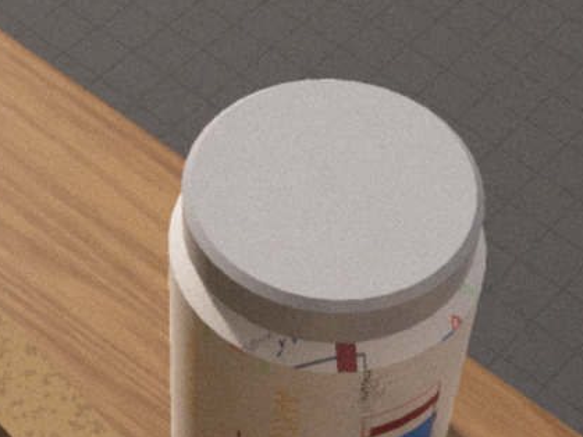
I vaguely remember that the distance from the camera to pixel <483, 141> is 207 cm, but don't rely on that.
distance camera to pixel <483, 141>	139.9 cm
